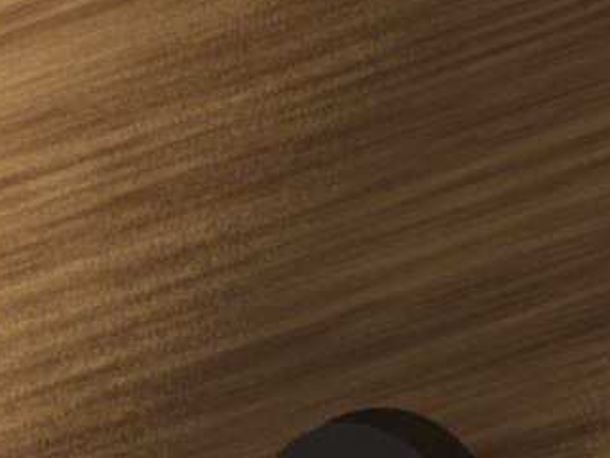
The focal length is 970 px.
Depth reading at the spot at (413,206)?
28.3 centimeters
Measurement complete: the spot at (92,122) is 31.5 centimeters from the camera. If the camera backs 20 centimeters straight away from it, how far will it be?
51.5 centimeters
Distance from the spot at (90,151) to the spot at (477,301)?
13.1 centimeters
